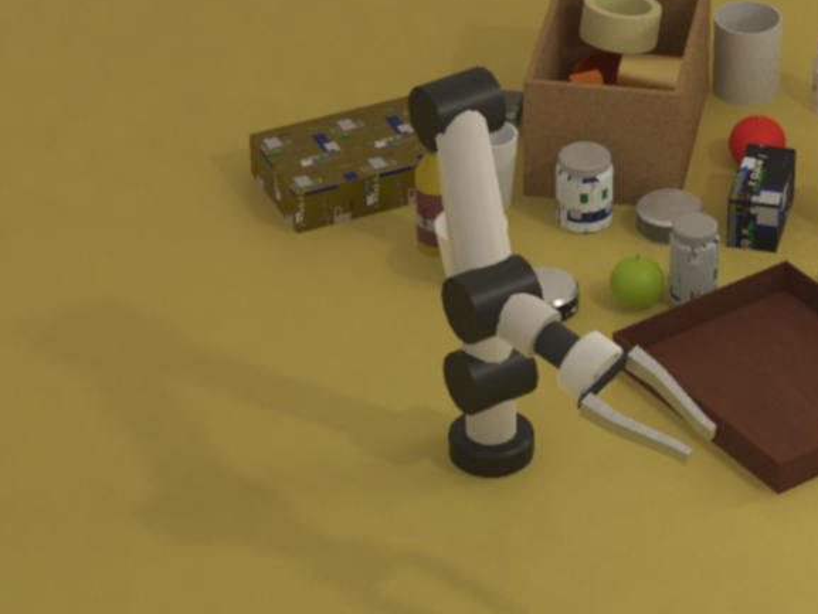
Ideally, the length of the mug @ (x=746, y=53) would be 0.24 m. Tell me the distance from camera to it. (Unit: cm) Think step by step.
Actual size ≈ 14.3 cm
Endpoints: (745, 105), (748, 0)
Apparent size = √((748 - 745)² + (105 - 0)²) = 105 px
Focal length ≈ 3590 px
Depth = focal length × actual size / apparent size = 3590 × 14.3 / 105 = 488.9 cm
